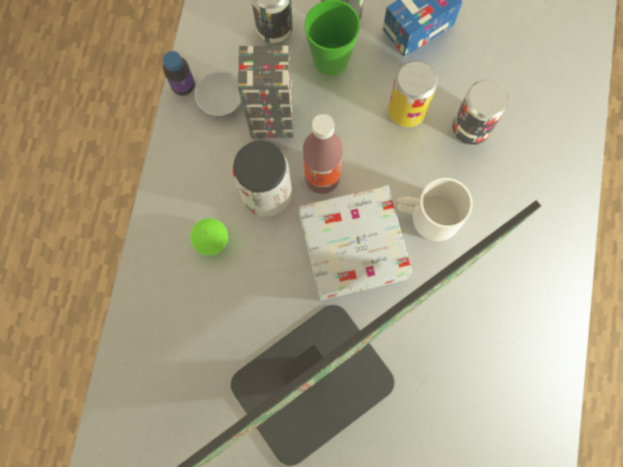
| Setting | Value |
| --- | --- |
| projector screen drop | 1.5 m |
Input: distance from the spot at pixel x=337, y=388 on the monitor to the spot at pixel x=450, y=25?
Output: 0.661 m
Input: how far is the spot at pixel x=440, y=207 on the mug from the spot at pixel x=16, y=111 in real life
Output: 1.511 m
